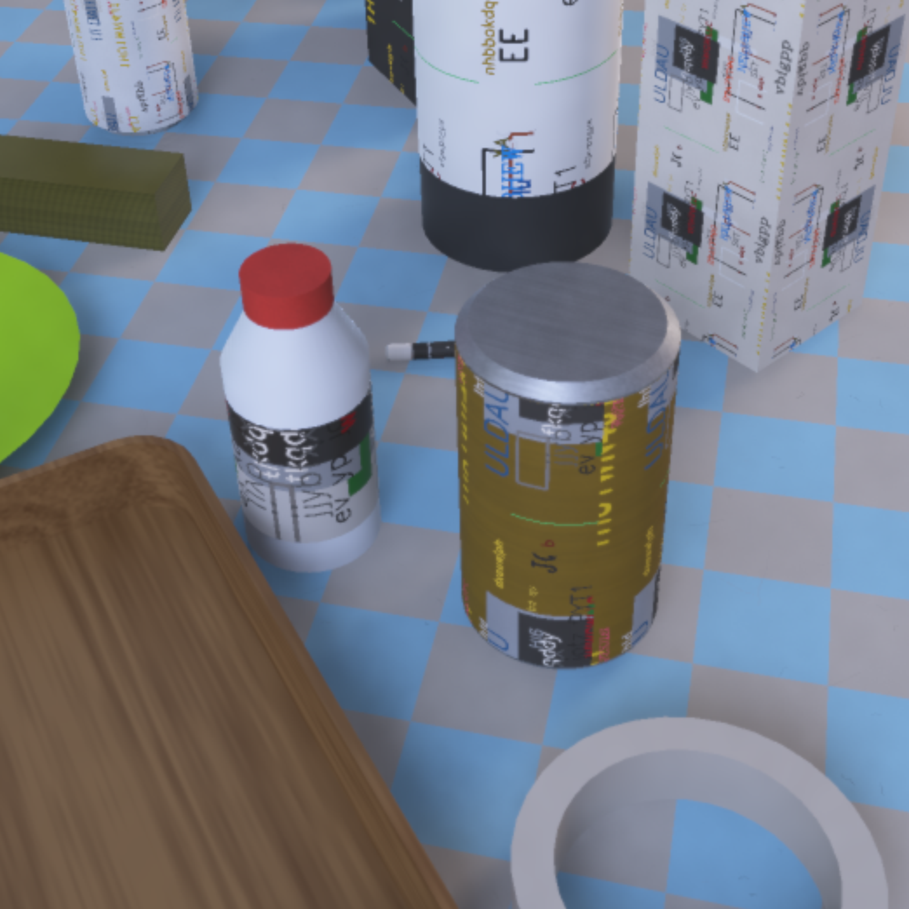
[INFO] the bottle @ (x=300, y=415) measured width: 4.8 cm.
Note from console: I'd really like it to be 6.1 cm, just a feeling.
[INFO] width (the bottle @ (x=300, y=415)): 4.8 cm.
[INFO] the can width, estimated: 6.3 cm.
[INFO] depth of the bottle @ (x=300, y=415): 49.2 cm.
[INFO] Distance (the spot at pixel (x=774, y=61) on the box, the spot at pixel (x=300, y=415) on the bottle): 20.7 cm.
